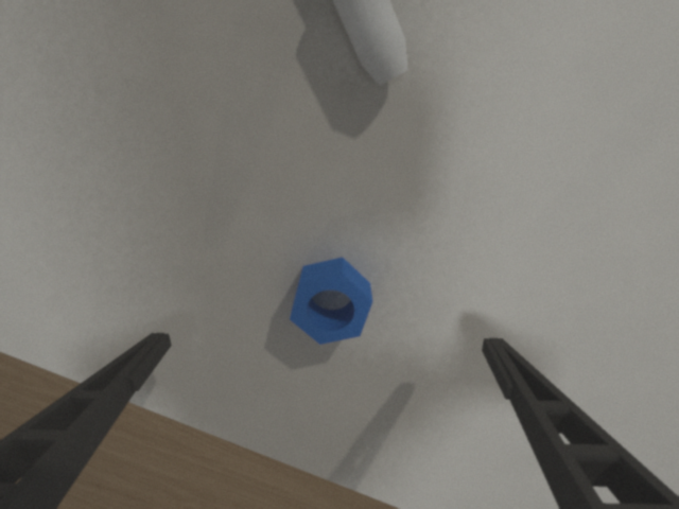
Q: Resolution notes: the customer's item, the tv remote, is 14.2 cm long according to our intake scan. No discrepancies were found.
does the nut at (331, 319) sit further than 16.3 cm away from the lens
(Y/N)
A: N
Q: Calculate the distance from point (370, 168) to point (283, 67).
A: Taking depth into account, point (370, 168) and point (283, 67) are 4 cm apart.
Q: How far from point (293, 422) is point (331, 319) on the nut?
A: Point (331, 319) on the nut and point (293, 422) are 6.3 cm apart.
